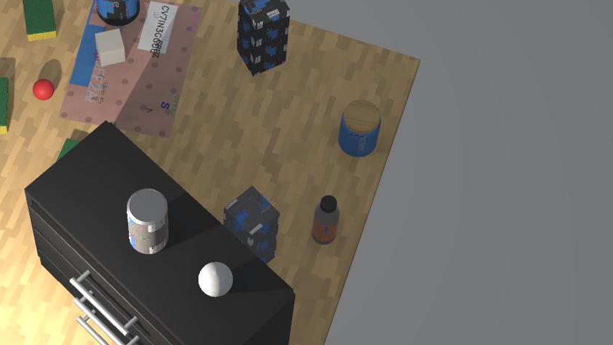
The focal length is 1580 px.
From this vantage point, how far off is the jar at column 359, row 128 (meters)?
Roughly 2.98 m

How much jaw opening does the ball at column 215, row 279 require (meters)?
Roughly 0.06 m

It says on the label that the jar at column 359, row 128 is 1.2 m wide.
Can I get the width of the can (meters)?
Roughly 0.06 m

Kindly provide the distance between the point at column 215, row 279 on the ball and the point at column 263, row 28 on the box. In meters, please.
Roughly 0.62 m

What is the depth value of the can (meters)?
Roughly 2.55 m

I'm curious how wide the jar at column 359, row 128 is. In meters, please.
About 0.07 m, going by the photo. Is 1.2 m a typo?

